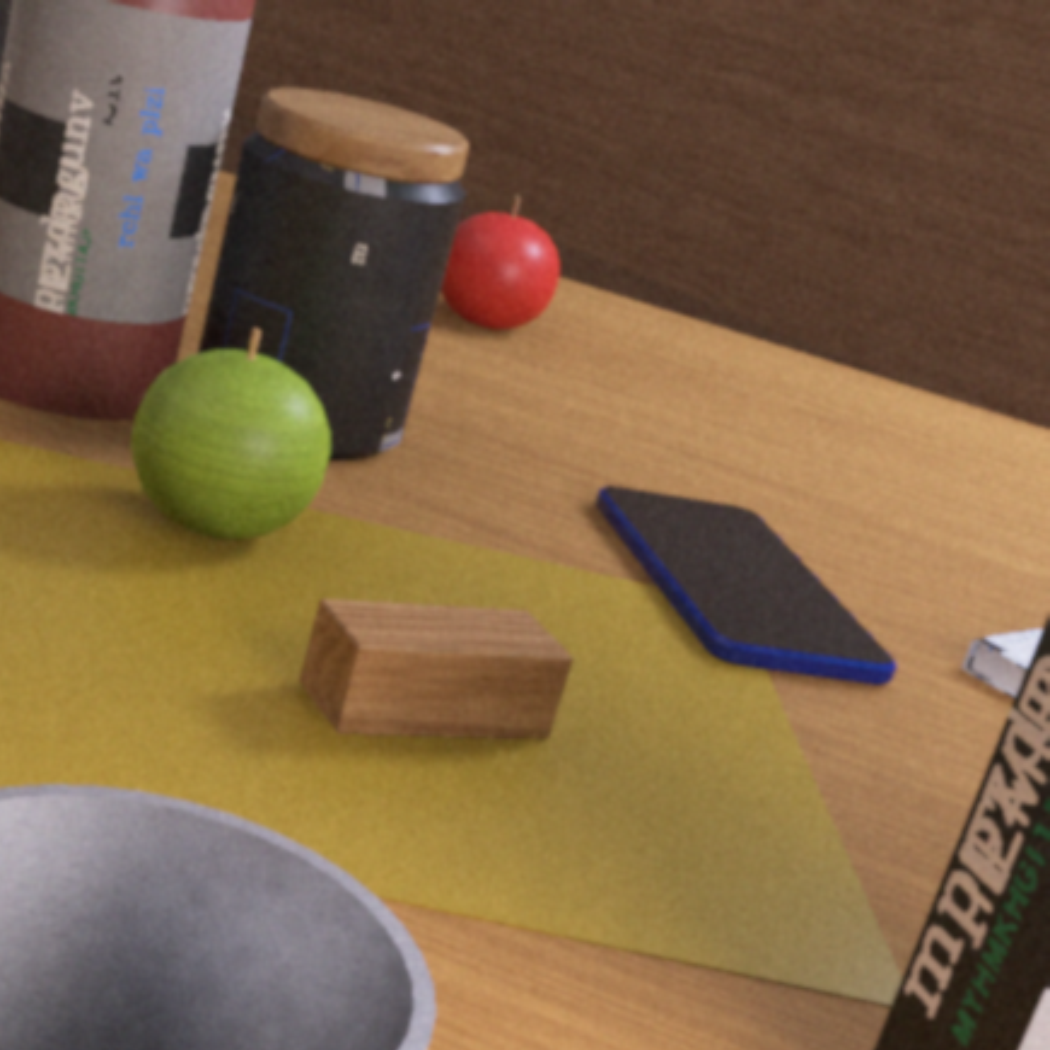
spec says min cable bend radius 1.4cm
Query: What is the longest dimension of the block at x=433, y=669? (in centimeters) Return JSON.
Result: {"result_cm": 7.8}
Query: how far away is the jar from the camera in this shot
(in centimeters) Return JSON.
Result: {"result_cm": 78.1}
